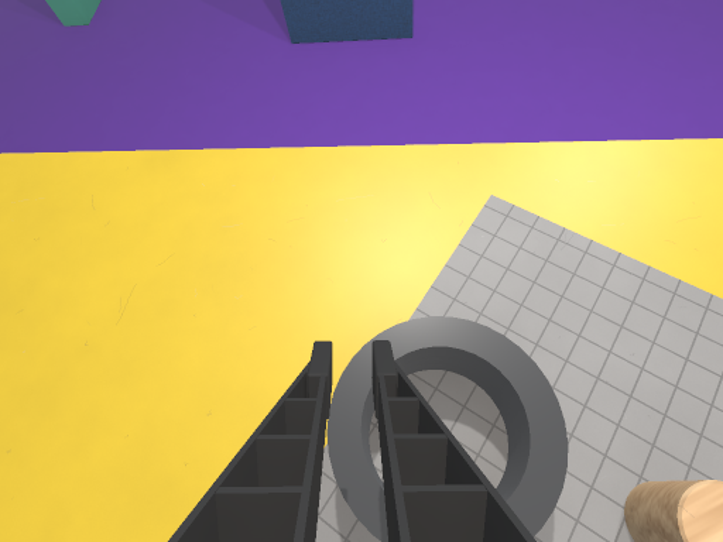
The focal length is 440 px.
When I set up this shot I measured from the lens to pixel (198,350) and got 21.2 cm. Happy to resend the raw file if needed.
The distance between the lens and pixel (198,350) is 21.2 cm.
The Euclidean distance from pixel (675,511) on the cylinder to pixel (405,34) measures 122.9 cm.
